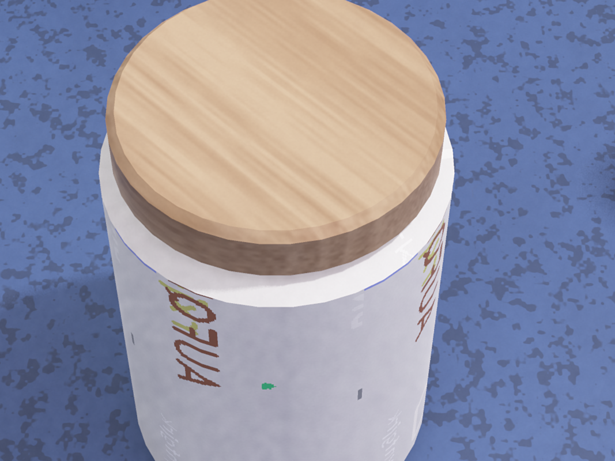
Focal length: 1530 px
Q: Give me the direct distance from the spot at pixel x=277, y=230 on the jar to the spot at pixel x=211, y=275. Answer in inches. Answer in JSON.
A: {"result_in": 0.9}
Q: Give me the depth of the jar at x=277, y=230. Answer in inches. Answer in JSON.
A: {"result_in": 12.3}
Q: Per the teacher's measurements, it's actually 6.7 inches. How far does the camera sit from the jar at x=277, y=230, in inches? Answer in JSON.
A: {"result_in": 6.7}
